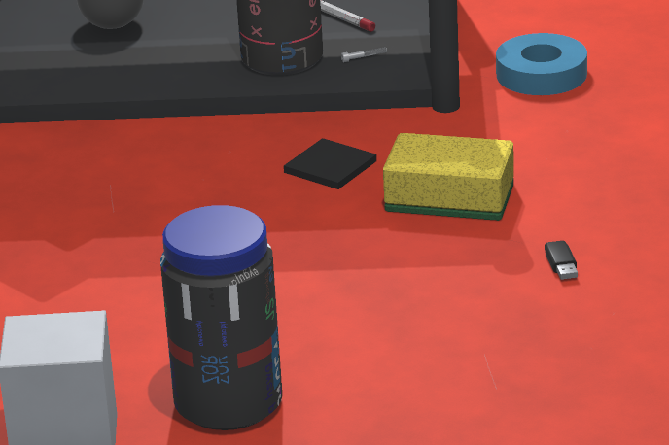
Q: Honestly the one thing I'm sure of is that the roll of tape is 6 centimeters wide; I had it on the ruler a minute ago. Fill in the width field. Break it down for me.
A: Physical size = 6.0 cm (given)
So the width is 6.0 cm.
